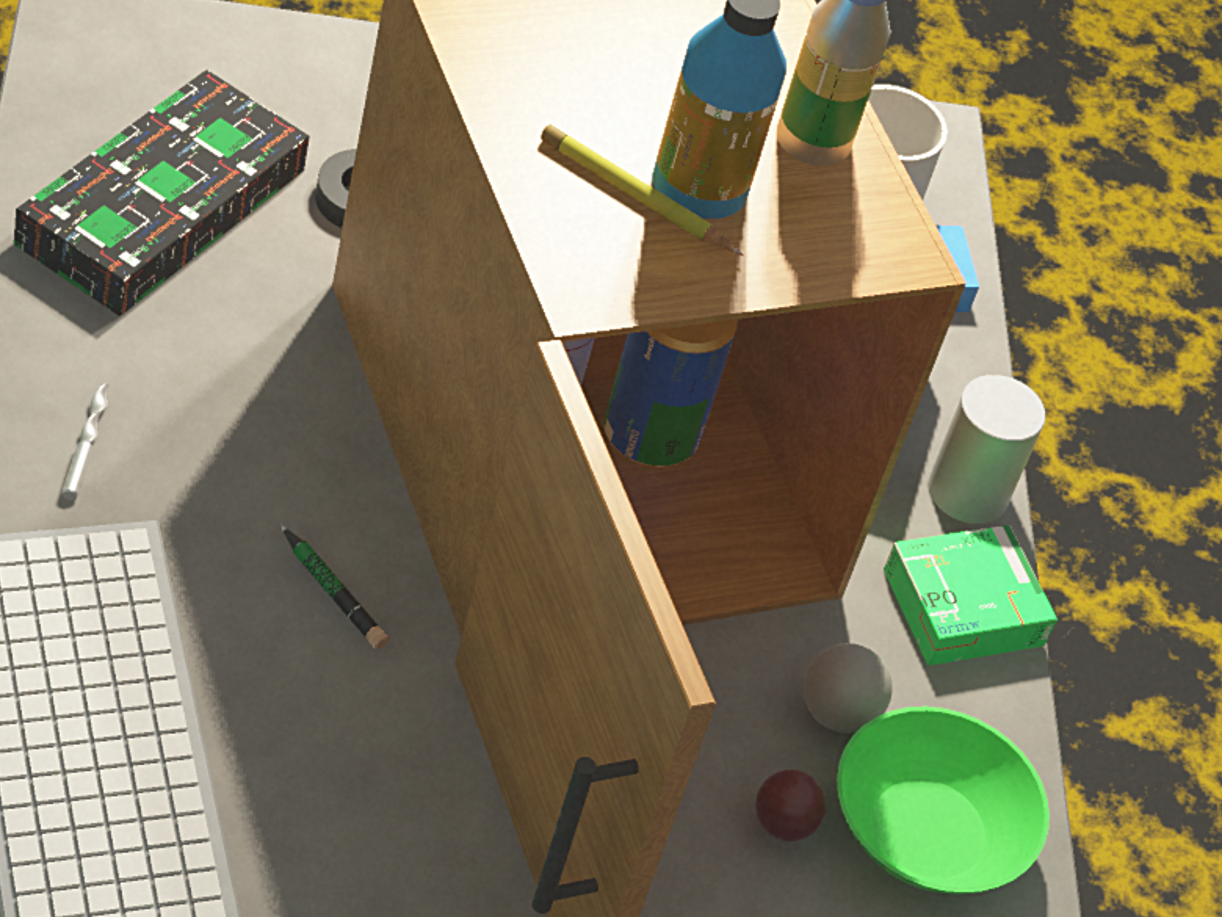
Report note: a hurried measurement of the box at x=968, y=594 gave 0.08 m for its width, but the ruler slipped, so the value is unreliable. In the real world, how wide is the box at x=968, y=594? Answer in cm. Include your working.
Depth ≈ 197.8 cm
Edges: (901, 605), (1037, 582)
Size in pixels = √((1037 - 901)² + (605 - 582)²) = 138 px
Focal length ≈ 3060 px
Actual size = depth × size in pixels / focal length = 197.8 × 138 / 3060 = 8.9 cm
